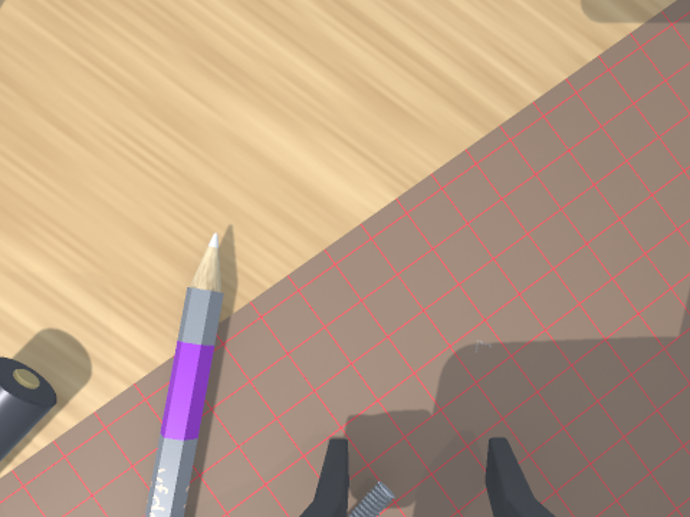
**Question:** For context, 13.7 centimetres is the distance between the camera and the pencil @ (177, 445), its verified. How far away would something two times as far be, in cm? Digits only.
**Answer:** 27.4

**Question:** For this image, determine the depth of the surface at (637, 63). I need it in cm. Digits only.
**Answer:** 15.9

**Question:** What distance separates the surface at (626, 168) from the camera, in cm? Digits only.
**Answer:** 15.5

